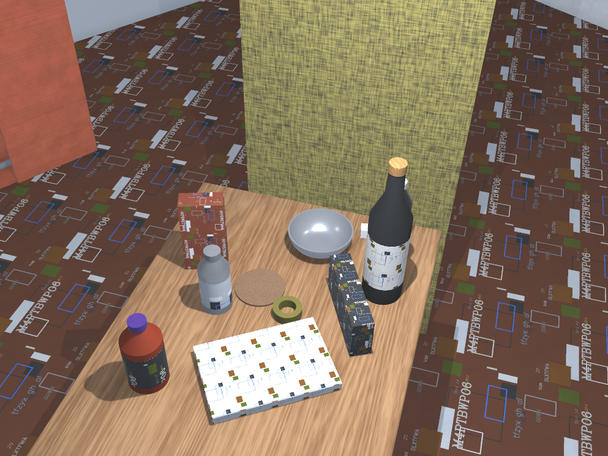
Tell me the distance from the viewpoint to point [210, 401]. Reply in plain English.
The range from the camera to point [210, 401] is 112.6 cm.
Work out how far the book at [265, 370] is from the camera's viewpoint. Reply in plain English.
The book at [265, 370] sits 117.4 cm from the camera.
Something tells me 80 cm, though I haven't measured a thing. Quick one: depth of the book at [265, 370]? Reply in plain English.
The z-distance from the camera to the book at [265, 370] is 117.4 cm.
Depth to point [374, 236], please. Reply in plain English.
The distance from the camera to point [374, 236] is 120.8 cm.
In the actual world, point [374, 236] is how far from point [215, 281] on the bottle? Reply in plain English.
A straight line from point [215, 281] on the bottle to point [374, 236] would be 28.7 cm long.
